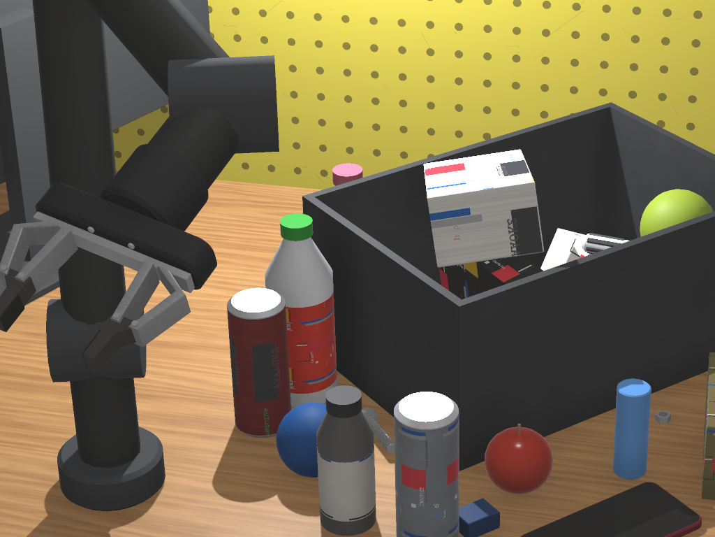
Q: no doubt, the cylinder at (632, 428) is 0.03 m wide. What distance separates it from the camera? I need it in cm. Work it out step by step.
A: Real span = 3.0 cm (as stated)
Opposite edges: (615, 428), (648, 430)
Apparent span = √((648 - 615)² + (430 - 428)²) = 33 px
Focal length ≈ 1820 px
Distance from the camera = focal length × real span / apparent span = 1820 × 3.0 / 33 = 165.5 cm
